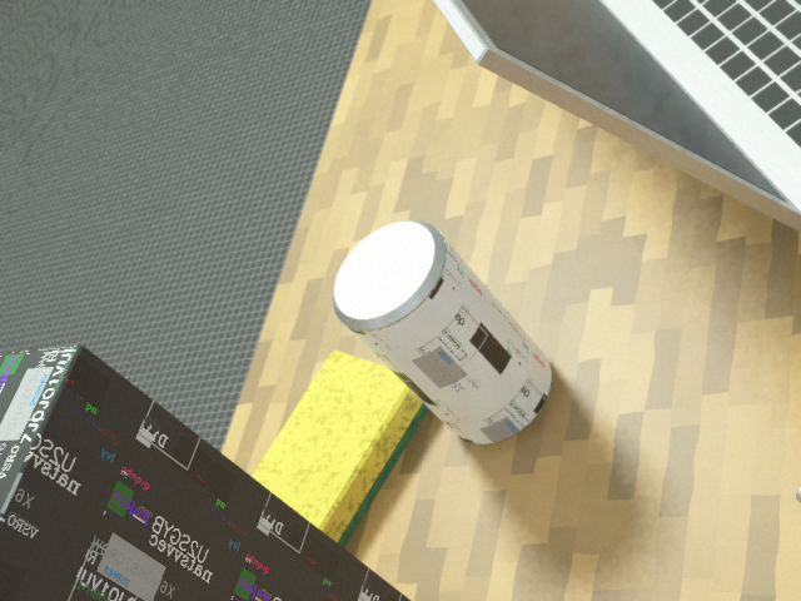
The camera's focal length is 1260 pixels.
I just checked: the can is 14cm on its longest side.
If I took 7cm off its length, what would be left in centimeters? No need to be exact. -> That would be 7cm.
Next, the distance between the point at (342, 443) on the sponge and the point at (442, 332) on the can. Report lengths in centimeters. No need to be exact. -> Straight line: 14cm.
